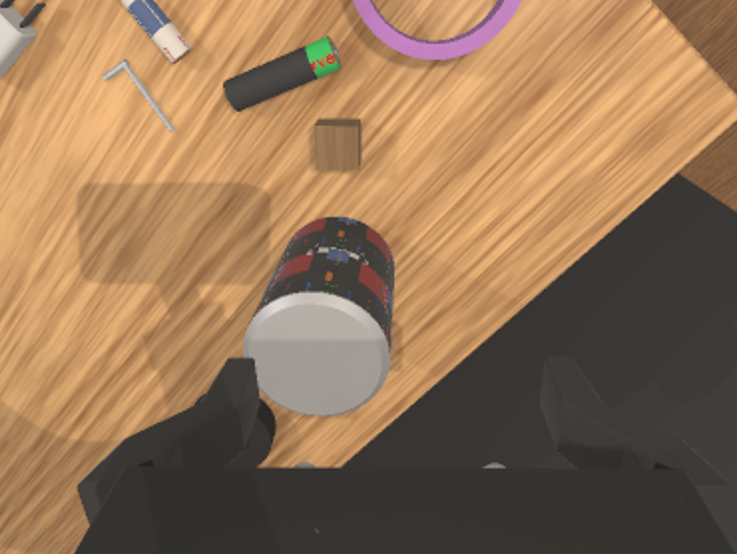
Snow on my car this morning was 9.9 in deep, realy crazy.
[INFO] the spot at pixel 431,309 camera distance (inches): 15.4
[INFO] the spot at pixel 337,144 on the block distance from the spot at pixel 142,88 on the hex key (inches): 4.7
